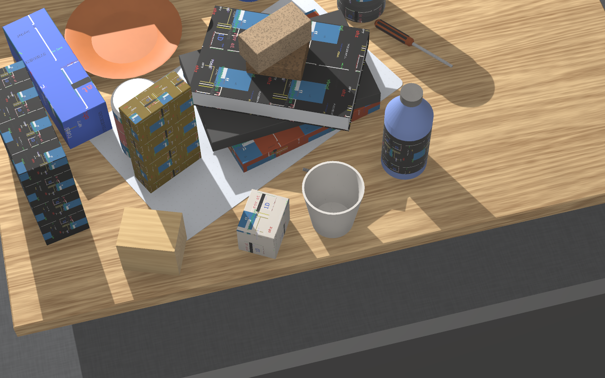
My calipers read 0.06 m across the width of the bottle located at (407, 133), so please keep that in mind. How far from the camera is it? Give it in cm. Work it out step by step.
Real size = 6.0 cm, as given
Opposite edges: (383, 129), (430, 133)
Size in the image = √((430 - 383)² + (133 - 129)²) = 47 px
Focal length ≈ 1220 px
Distance from the camera = focal length · real size / size in the image = 1220 · 6.0 / 47 = 155.7 cm
